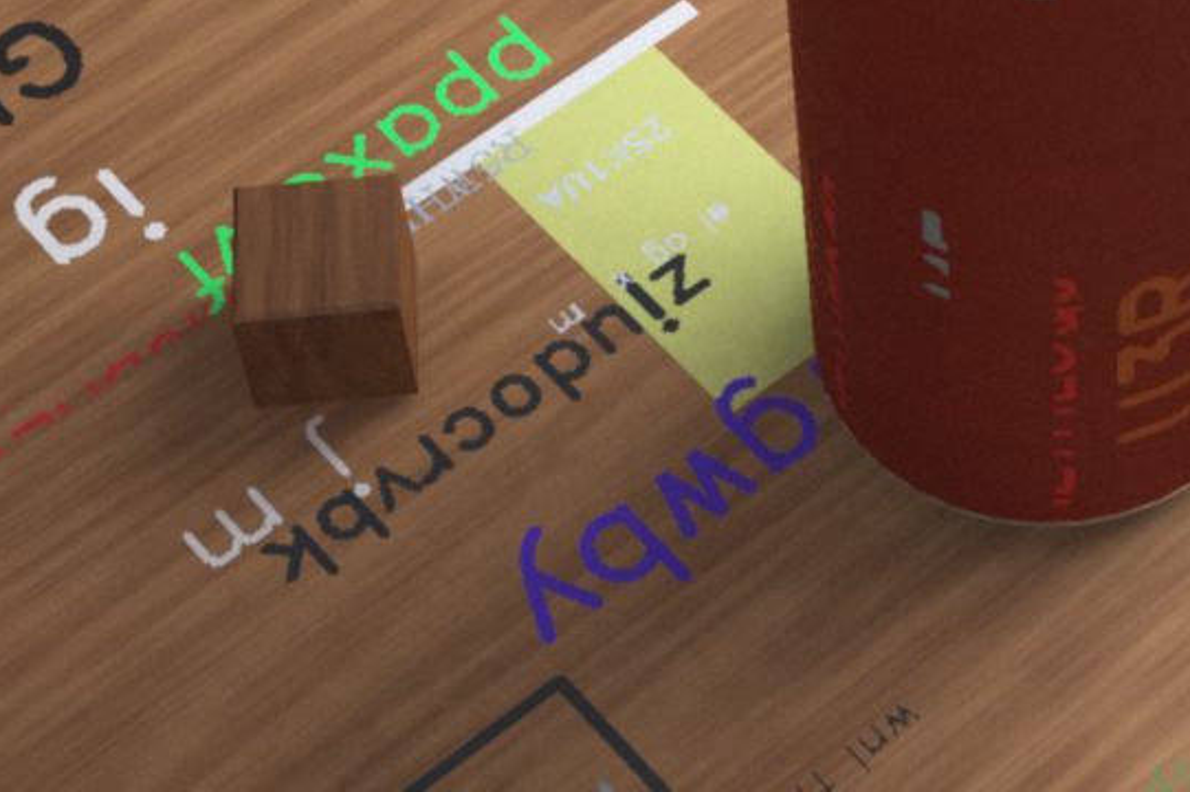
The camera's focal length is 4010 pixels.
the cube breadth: 20 millimeters
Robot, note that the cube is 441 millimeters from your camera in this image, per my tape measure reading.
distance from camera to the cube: 441 millimeters
